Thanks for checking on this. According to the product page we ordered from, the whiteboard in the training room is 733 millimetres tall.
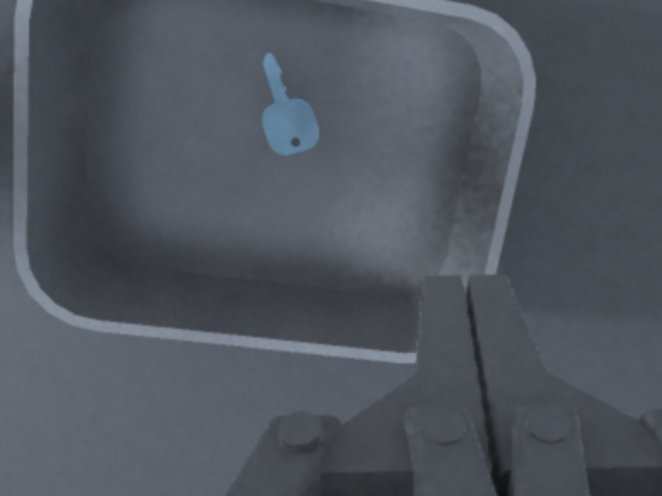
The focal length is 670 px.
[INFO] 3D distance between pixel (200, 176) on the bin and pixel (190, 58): 49 millimetres
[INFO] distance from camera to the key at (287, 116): 288 millimetres
